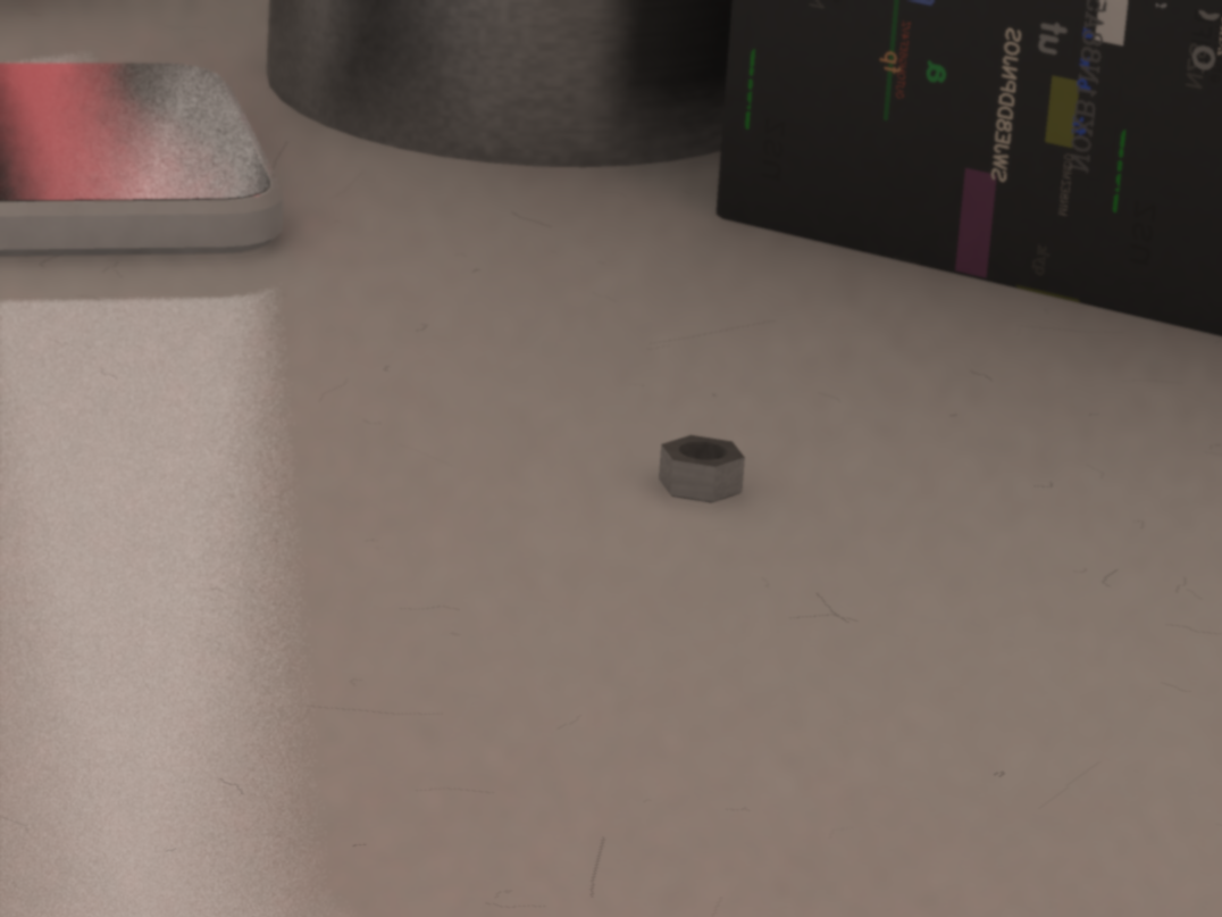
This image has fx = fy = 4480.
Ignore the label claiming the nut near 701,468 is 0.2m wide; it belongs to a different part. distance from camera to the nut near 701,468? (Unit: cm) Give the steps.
Physical size ≈ 1.1 cm
Edge pixels: (660, 465), (743, 472)
Apparent size = √((743 - 660)² + (472 - 465)²) = 83 px
Depth = focal length · physical size / apparent size = 4480 · 1.1 / 83 = 59.4 cm
